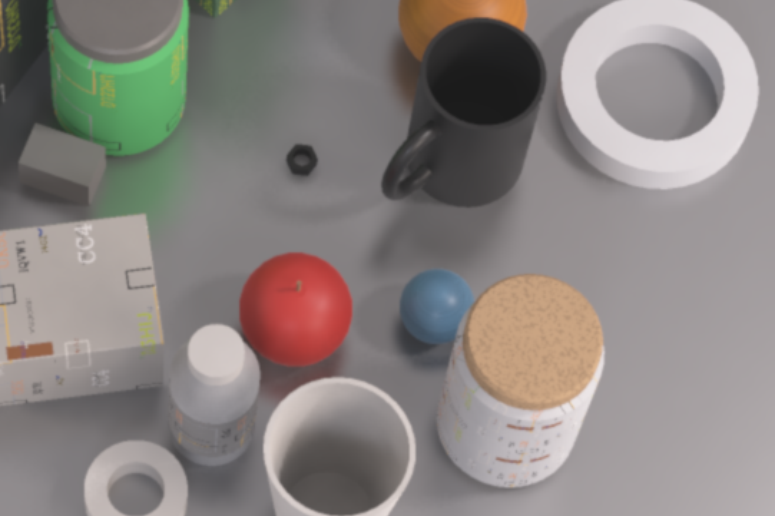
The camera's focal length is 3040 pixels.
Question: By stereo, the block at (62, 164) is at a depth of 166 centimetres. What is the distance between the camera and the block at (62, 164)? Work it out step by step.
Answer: Distance = 166.0 cm, as given
Answer: 166.0 cm
